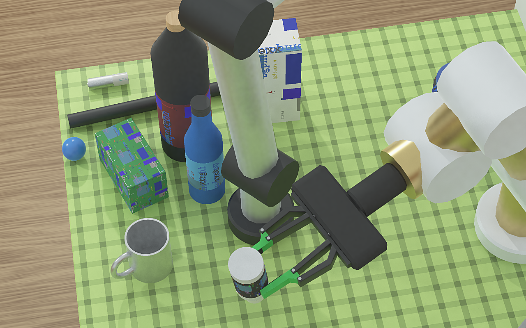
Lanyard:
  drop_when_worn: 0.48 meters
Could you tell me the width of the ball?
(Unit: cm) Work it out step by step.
Depth ≈ 212.0 cm
Edge pixels: (62, 148), (86, 148)
Span in the image = 86 - 62 = 24 px
Focal length ≈ 1280 px
Physical span = depth * span in the image / focal length = 212.0 * 24 / 1280 = 4.0 cm
